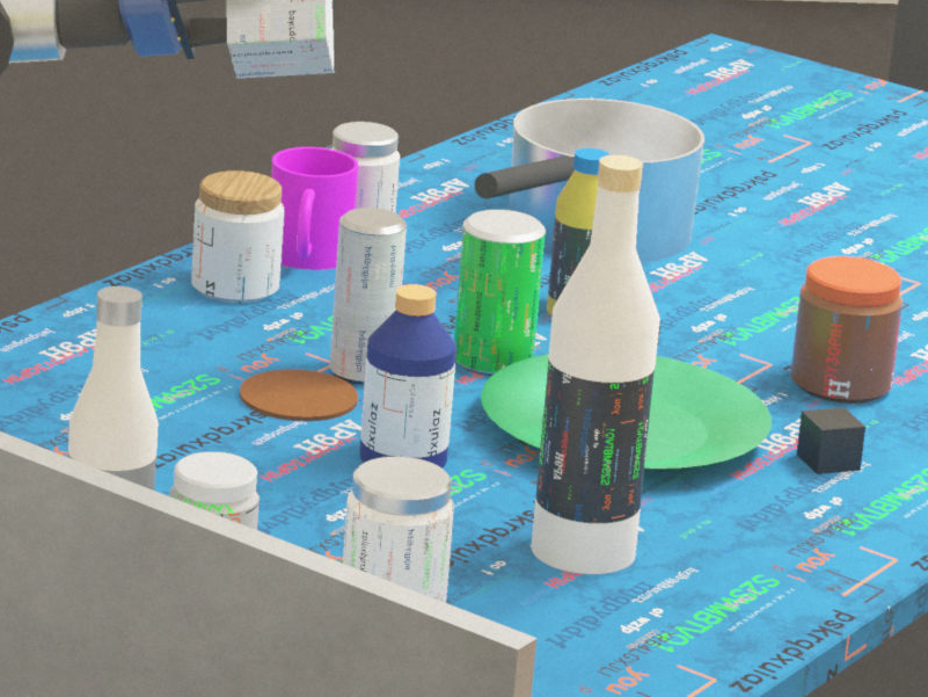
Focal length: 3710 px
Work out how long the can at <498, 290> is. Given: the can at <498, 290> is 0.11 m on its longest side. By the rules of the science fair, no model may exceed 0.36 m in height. 0.11 m
